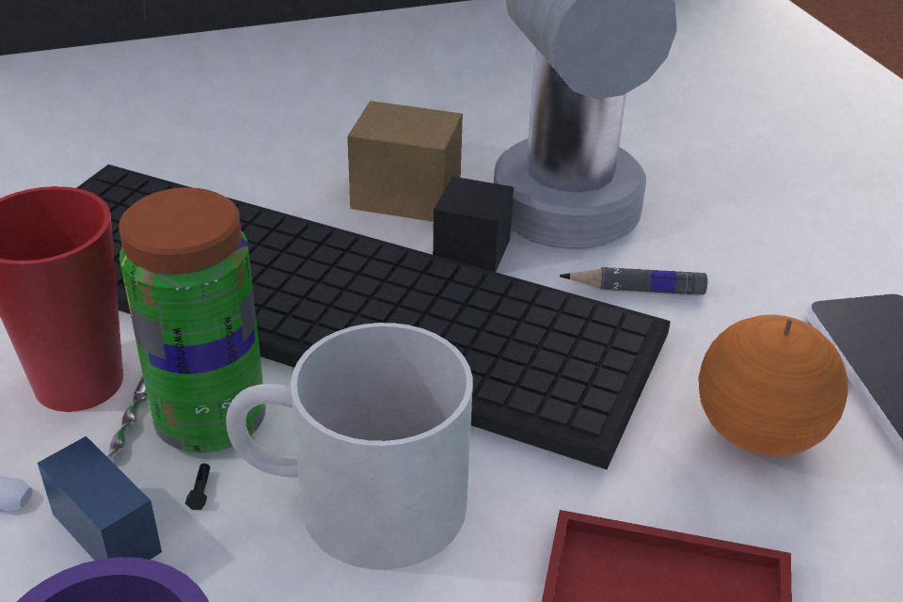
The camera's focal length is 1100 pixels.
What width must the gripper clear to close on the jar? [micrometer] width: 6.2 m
About 6.2 cm, going by the photo. Is 6.2 m a typo?
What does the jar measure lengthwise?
It comes to about 14.5 cm.
